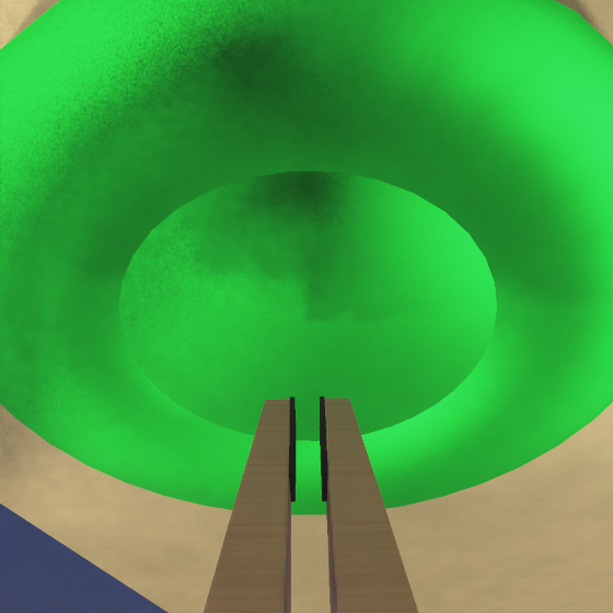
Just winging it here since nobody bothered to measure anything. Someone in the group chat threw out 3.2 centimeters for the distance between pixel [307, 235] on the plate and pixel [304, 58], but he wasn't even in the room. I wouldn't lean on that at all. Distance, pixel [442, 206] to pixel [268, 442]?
6.7 centimeters
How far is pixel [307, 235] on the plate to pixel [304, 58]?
4.3 centimeters
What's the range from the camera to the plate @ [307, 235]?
11.5 centimeters
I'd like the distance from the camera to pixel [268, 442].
9.9 centimeters
